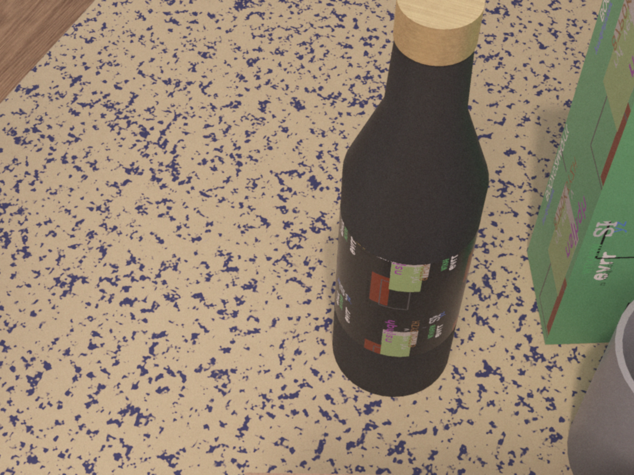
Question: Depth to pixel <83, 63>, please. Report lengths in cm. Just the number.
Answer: 67.1

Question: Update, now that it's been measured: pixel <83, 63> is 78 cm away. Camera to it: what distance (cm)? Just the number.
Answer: 78

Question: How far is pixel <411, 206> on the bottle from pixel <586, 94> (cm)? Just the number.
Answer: 12.5

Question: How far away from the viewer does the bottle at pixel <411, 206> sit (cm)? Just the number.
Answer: 49.1

